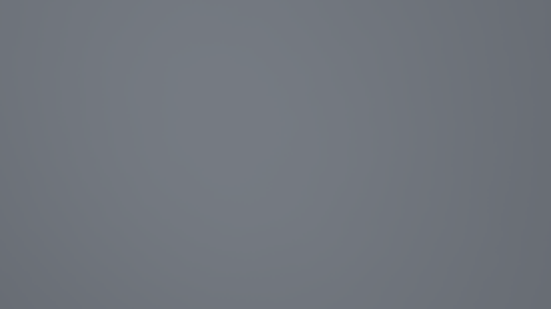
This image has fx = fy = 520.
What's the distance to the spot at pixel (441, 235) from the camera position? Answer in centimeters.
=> 48.2
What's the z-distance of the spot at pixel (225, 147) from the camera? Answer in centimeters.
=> 36.6
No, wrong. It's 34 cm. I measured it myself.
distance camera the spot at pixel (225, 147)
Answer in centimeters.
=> 34
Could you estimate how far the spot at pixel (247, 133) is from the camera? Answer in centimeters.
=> 34
